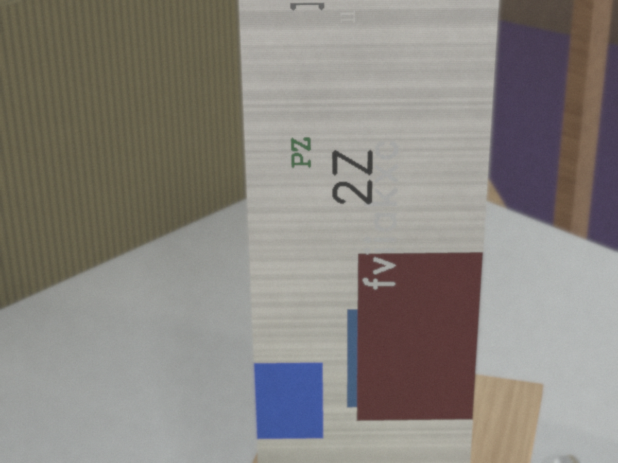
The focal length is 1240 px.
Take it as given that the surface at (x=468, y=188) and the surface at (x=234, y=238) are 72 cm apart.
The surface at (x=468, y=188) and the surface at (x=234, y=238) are 72 cm apart.
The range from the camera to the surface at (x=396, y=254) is 31.4 cm.
